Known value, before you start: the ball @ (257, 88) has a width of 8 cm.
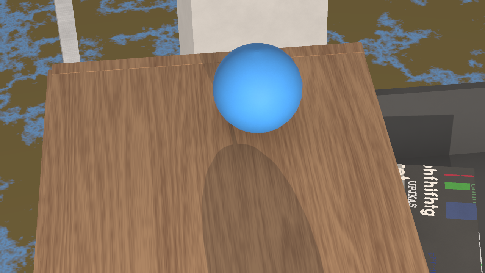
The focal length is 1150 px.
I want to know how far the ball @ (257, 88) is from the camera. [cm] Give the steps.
True size ~ 8.0 cm (your figure)
Edges: (212, 87), (302, 87)
Apparent size = 302 - 212 = 90 px
Depth = focal length * true size / apparent size = 1150 * 8.0 / 90 = 102.2 cm
